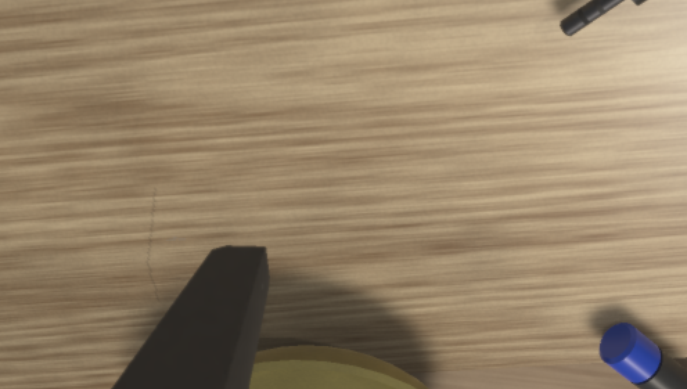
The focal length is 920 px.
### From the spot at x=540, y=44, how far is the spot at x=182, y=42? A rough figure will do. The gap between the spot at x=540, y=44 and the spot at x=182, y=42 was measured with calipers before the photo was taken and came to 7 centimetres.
7 centimetres

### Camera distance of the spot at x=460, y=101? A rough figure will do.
approximately 19 centimetres

